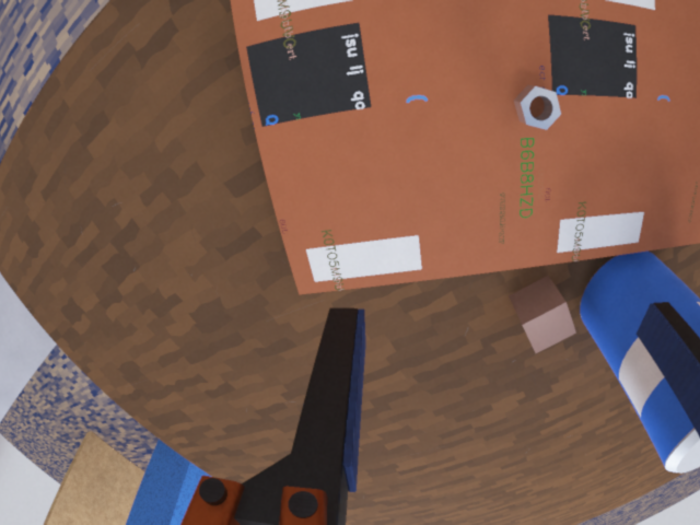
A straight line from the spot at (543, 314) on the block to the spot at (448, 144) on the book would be 102 mm long.
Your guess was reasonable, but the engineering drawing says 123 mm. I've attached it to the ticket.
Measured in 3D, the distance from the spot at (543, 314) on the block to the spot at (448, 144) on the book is 123 mm.
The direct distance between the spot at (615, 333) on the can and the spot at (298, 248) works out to 202 mm.
